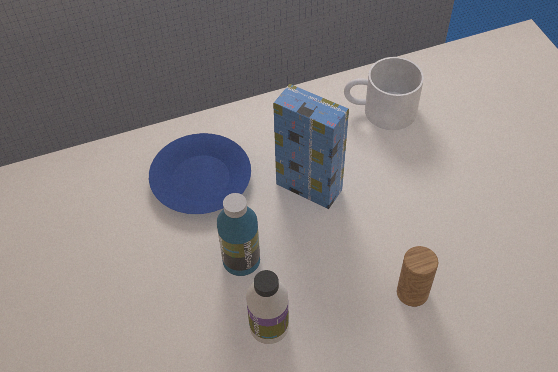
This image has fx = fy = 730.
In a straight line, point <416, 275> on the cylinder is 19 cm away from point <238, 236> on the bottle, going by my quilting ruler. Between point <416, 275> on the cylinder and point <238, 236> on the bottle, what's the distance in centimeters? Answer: 19 cm.
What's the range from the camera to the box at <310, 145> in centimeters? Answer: Around 81.1 cm.
